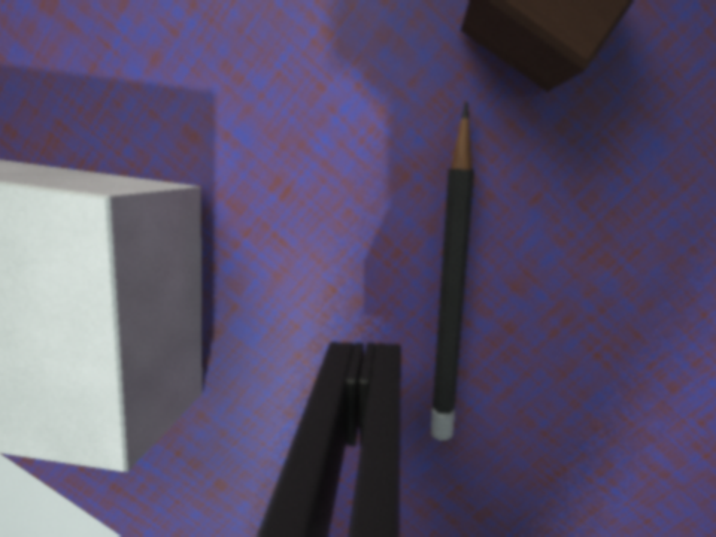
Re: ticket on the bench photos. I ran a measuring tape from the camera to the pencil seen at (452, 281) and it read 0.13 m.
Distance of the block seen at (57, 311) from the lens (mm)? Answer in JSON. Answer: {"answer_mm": 114}
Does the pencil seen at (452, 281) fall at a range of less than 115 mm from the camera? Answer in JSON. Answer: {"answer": false}
